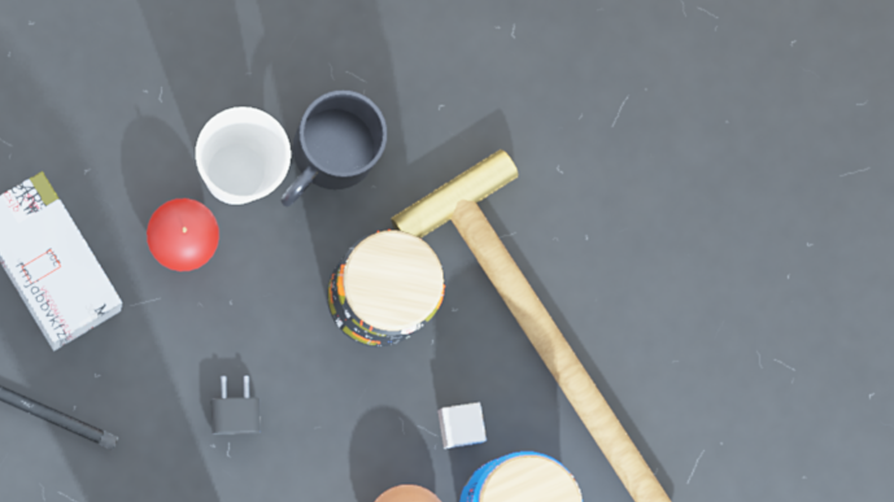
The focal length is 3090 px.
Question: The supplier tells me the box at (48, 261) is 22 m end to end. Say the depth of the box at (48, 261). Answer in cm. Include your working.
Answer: 22 m can't be right, so I'll go by the picture.
Actual span: about 13.1 cm
Edges: (7, 192), (89, 328)
Apparent span = sqrt((89 - 7)^2 + (328 - 192)^2) = 159 px
Distance from the camera = focal length * actual span / apparent span = 3090 * 13.1 / 159 = 254.6 cm
